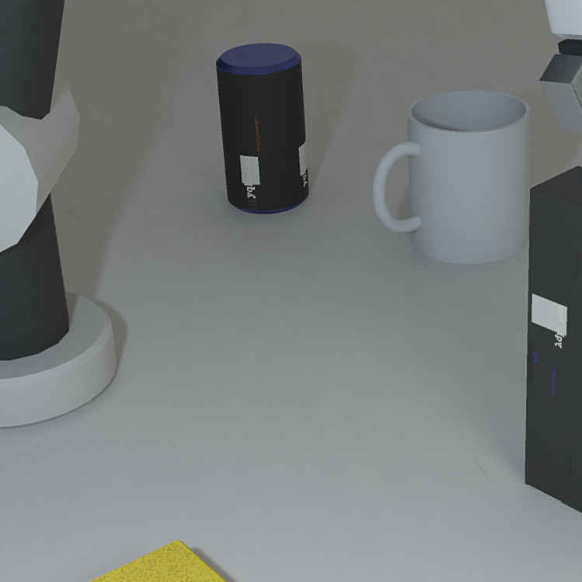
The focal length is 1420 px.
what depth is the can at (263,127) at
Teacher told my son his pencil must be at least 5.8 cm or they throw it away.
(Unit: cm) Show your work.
Physical size ≈ 6.5 cm
Edges: (222, 131), (304, 125)
Size in pixels = √((304 - 222)² + (131 - 125)²) = 82 px
Depth = focal length · physical size / size in pixels = 1420 · 6.5 / 82 = 112.6 cm
